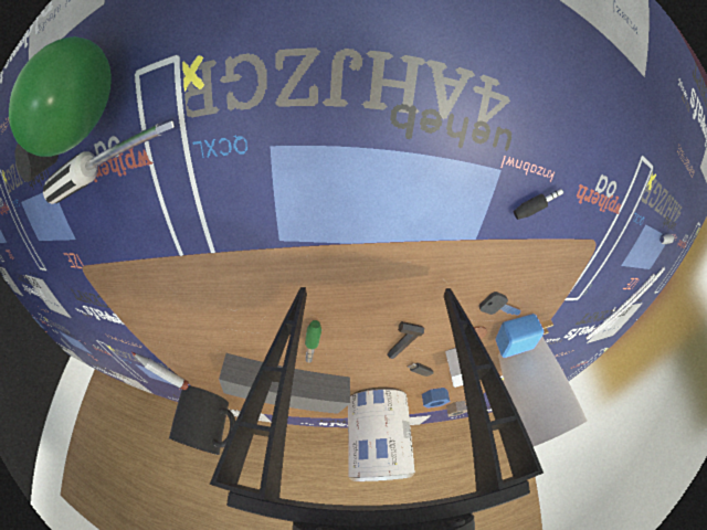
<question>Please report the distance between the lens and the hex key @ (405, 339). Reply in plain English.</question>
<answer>It's roughly 18 cm from the lens.</answer>
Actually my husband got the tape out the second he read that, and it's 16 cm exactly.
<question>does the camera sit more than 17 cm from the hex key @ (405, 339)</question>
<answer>no</answer>
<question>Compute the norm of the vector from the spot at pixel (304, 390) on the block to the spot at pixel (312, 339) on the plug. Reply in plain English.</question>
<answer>7 cm</answer>
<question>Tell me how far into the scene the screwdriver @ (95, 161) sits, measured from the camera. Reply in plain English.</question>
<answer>Depth: 6 cm.</answer>
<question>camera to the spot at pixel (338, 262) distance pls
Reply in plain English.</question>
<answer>12 cm.</answer>
